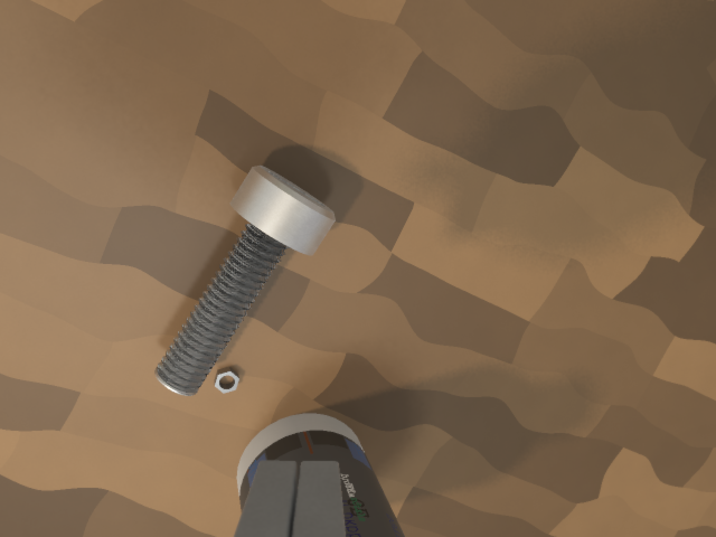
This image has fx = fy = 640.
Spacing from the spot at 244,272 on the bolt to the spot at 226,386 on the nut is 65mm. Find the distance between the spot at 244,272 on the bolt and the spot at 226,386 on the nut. 65mm
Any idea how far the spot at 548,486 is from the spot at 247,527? 278mm
